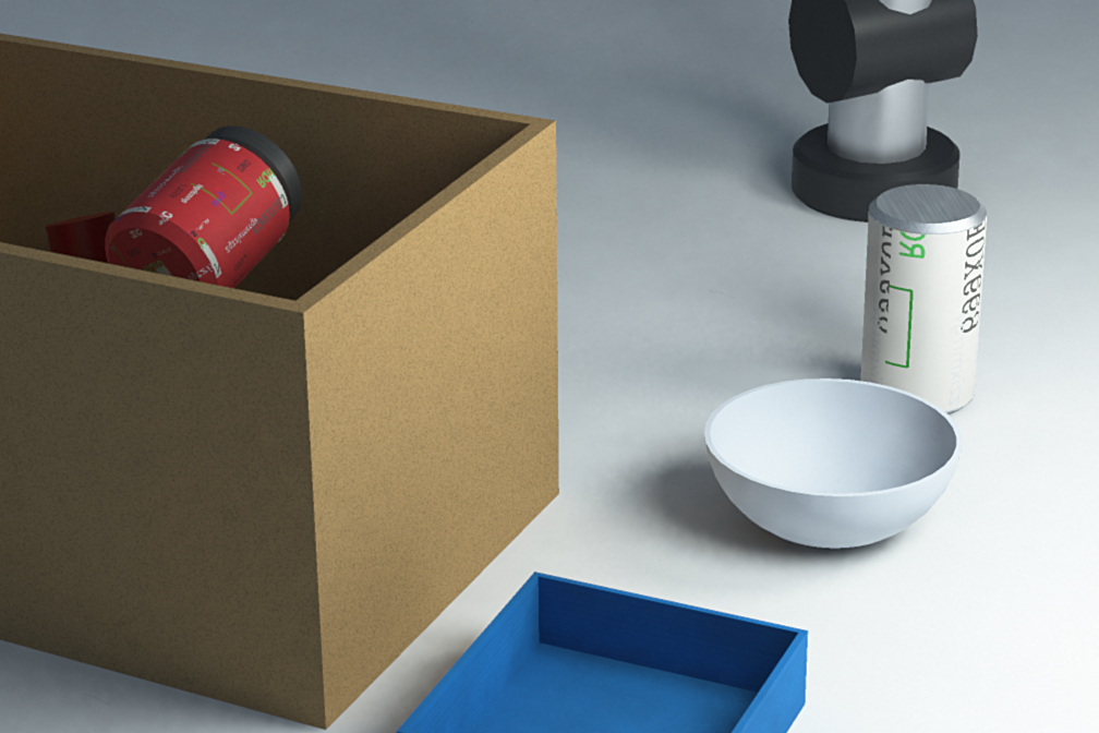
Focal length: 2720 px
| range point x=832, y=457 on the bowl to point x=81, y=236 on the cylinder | 43 centimetres |
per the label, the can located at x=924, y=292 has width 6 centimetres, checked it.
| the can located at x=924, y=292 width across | 6 centimetres |
